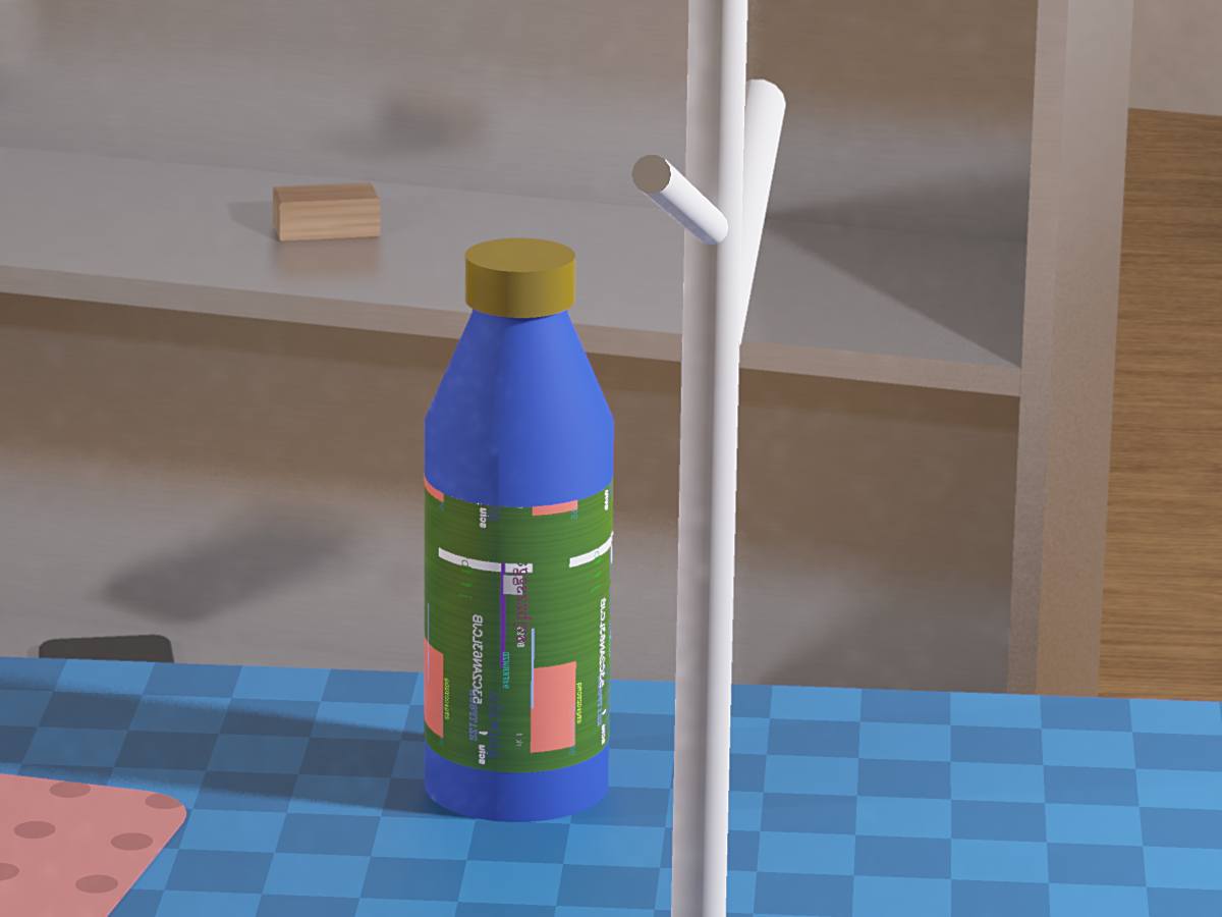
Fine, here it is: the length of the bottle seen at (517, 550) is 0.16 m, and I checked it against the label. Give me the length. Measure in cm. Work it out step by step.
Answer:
Real size = 16.0 cm (as stated)
No estimate is needed, so the answer is 16.0 cm.
